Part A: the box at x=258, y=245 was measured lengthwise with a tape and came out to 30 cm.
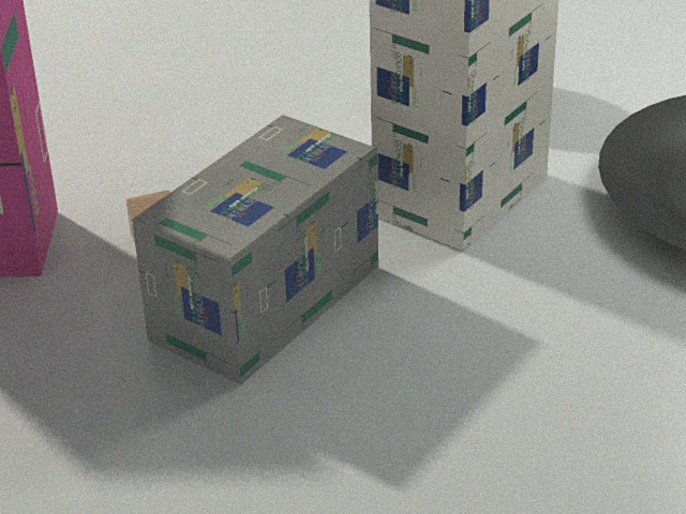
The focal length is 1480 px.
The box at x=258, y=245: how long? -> 30 cm
